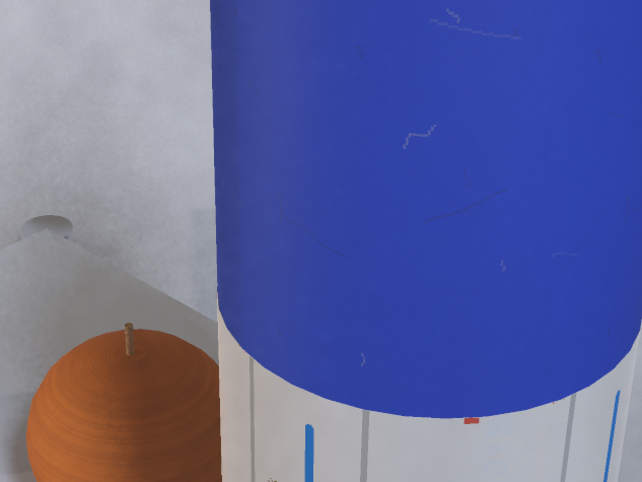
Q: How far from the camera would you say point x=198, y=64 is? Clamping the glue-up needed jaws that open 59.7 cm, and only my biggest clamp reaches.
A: 64.1 cm.
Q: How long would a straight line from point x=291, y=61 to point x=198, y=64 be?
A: 39 cm.
